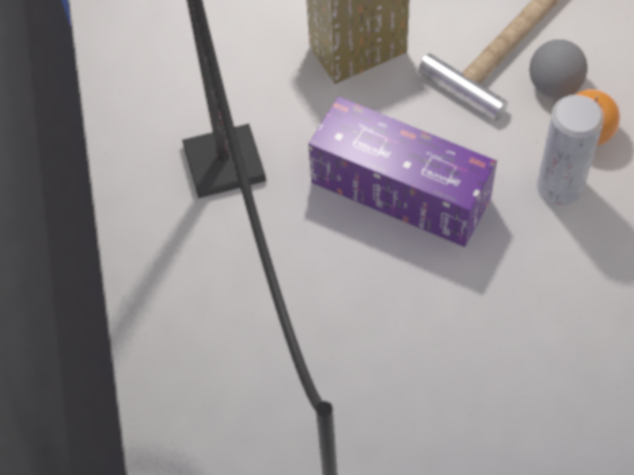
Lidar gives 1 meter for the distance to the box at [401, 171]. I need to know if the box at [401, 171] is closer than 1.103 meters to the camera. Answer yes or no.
Yes
